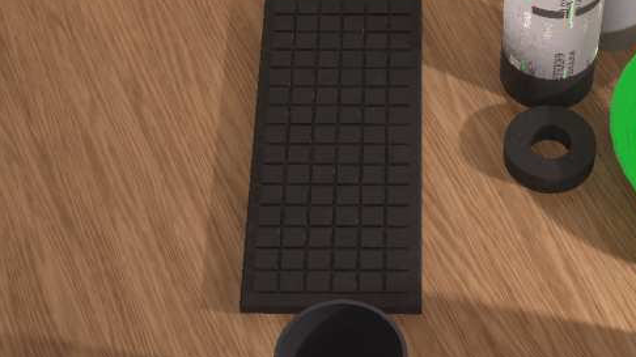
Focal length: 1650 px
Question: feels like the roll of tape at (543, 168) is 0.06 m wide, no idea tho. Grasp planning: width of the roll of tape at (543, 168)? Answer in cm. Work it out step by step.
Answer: Depth ≈ 126.1 cm
Edges: (504, 149), (596, 149)
Apparent size = 596 - 504 = 92 px
True size = depth * apparent size / focal length = 126.1 * 92 / 1650 = 7.0 cm
